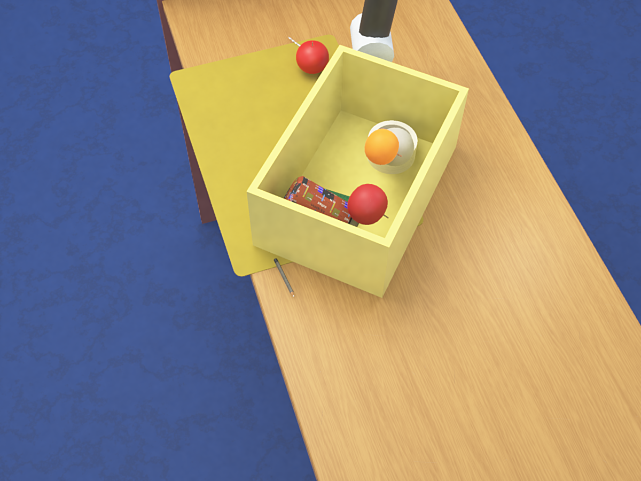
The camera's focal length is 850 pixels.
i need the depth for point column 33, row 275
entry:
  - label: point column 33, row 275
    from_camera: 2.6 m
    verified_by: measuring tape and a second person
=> 2.6 m from the camera.
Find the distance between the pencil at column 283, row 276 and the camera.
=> It's 1.54 m away.
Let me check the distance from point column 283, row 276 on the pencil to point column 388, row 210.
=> I get 0.25 m.
